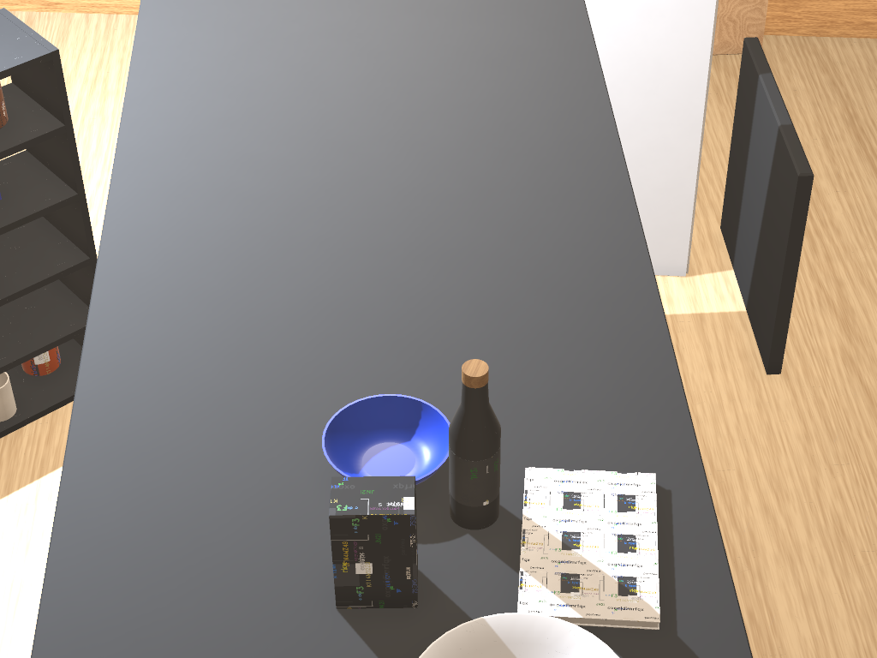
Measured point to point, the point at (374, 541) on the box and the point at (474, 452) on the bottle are 0.16 m apart.
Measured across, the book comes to 0.16 m.
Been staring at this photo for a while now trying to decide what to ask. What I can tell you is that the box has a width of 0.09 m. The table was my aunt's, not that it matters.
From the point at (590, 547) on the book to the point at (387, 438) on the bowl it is 0.3 m.
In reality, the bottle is 0.06 m wide.
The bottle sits 1.79 m from the camera.
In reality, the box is 0.09 m wide.
